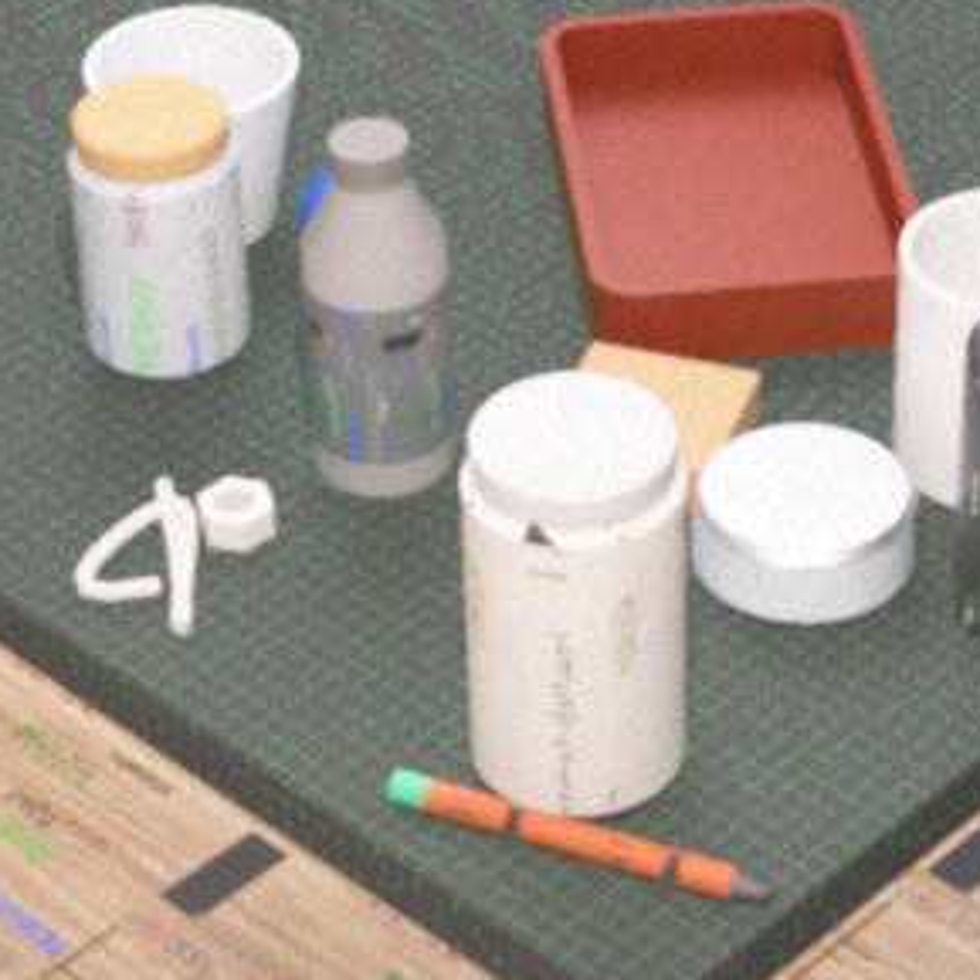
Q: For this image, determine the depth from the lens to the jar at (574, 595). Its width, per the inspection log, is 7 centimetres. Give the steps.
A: True span = 7.0 cm (from the question)
Edges: (466, 595), (683, 595)
Span in pixels = 683 - 466 = 217 px
Focal length ≈ 4190 px
Distance = focal length * true span / span in pixels = 4190 * 7.0 / 217 = 135.2 cm
